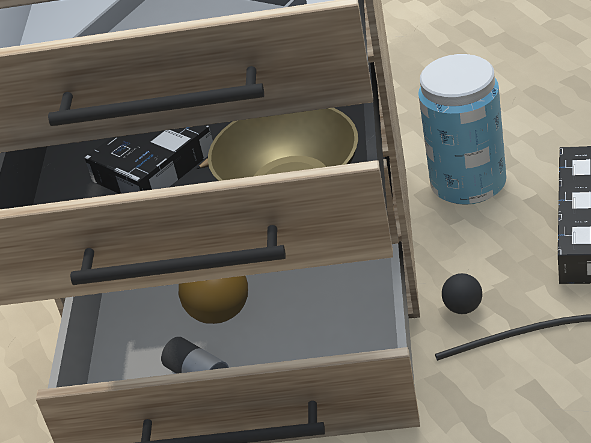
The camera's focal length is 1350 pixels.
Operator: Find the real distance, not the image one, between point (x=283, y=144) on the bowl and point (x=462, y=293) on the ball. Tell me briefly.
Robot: The distance from point (x=283, y=144) on the bowl to point (x=462, y=293) on the ball is 237mm.
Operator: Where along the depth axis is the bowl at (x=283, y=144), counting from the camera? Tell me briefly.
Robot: The z-distance from the camera to the bowl at (x=283, y=144) is 1209mm.
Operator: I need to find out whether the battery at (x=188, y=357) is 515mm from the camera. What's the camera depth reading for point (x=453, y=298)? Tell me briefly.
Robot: Seen from the camera, point (x=453, y=298) lies at a depth of 1302mm.
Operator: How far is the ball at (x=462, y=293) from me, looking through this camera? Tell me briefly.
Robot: The depth of the ball at (x=462, y=293) is 1298mm.
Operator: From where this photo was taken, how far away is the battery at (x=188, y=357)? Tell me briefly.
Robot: In camera coordinates, the battery at (x=188, y=357) has a depth of 1283mm.
